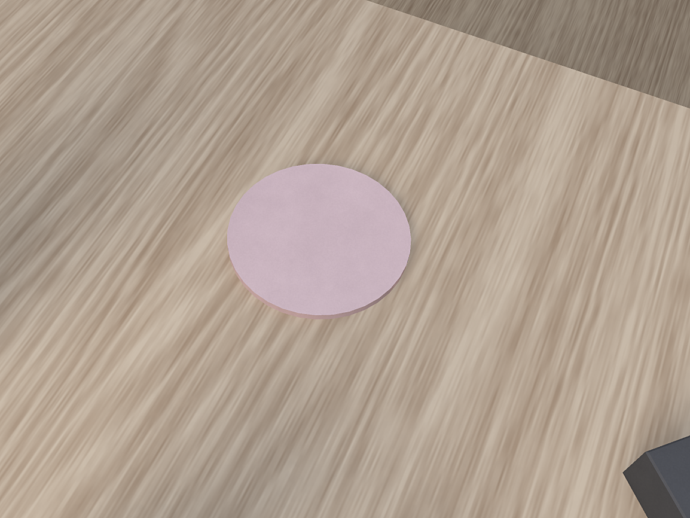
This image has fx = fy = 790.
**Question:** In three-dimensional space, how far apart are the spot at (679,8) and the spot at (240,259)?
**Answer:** 143.3 cm

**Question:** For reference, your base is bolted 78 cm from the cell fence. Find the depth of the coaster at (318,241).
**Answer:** About 38.6 cm.

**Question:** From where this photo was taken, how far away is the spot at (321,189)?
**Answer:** Roughly 40.3 cm from the viewpoint.

